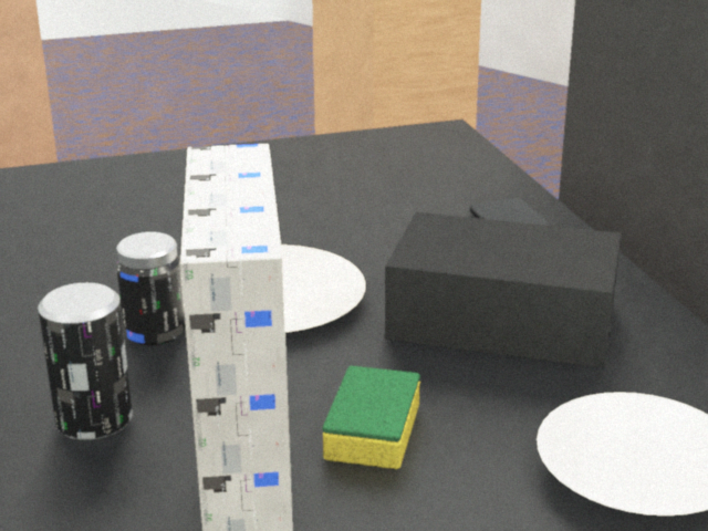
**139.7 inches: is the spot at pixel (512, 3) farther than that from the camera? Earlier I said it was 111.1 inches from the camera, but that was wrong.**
yes

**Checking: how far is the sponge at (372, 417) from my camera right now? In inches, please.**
approx. 36.4 inches

